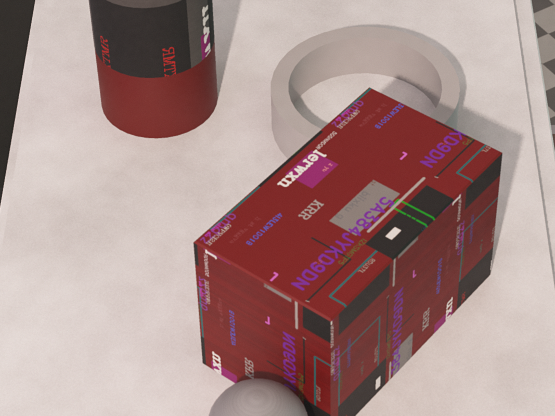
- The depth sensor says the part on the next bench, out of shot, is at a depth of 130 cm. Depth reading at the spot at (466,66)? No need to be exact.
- 91 cm
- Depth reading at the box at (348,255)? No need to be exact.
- 70 cm
